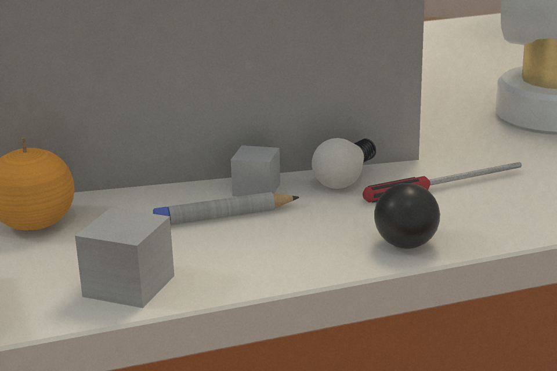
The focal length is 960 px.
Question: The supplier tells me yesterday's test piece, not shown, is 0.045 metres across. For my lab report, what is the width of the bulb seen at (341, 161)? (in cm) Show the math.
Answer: Distance ≈ 71.0 cm
Endpoints: (311, 162), (362, 164)
Apparent size = √((362 - 311)² + (164 - 162)²) = 51 px
True size = distance · apparent size / focal length = 71.0 · 51 / 960 = 3.8 cm
